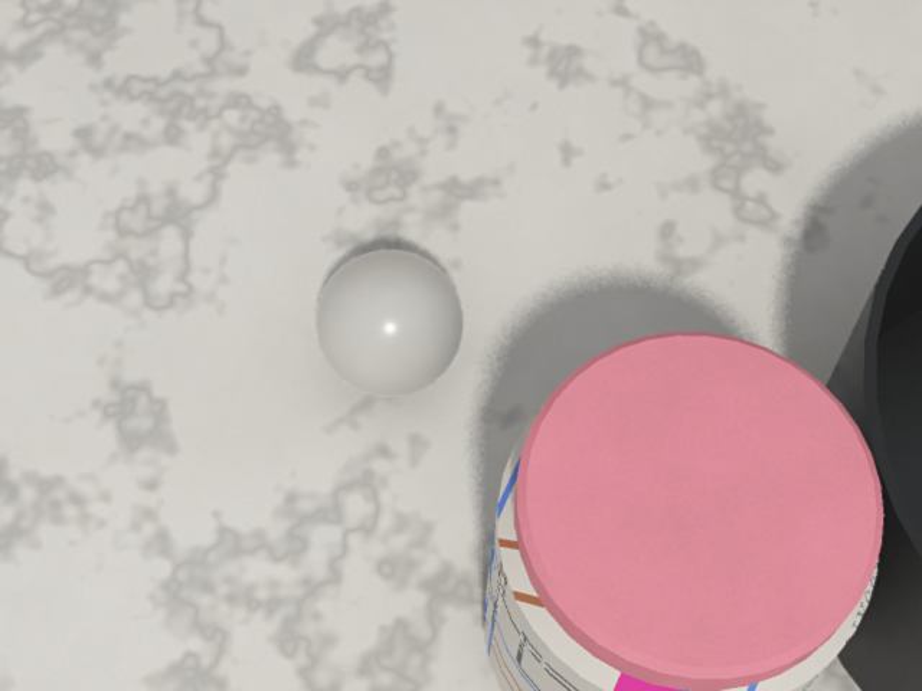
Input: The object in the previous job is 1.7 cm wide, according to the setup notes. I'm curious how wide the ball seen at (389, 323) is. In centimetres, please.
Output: roughly 4.2 cm
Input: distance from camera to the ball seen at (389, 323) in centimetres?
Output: The camera is 46.7 cm from the ball seen at (389, 323).
